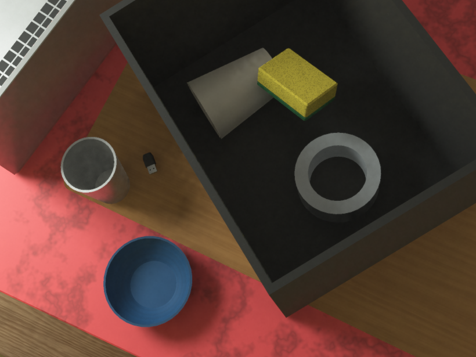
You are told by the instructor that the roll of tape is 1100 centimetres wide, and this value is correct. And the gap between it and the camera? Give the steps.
1100 centimetres can't be right, so I'll go by the picture.
True size ≈ 10.9 cm
Edge pixels: (295, 177), (379, 177)
Size in the image = 379 − 295 = 84 px
Focal length ≈ 760 px
Distance from the camera = focal length × true size ÷ size in the image = 760 × 10.9 ÷ 84 = 98.6 cm
